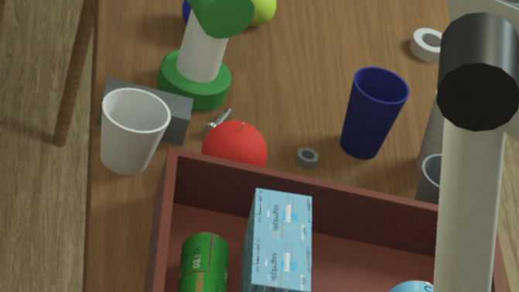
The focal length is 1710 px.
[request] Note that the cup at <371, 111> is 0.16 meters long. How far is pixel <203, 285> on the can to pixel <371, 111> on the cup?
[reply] 0.54 meters
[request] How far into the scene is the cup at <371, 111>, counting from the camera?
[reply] 2.92 meters
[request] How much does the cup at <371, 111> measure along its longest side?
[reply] 0.16 meters
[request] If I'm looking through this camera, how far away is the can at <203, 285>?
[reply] 2.54 meters
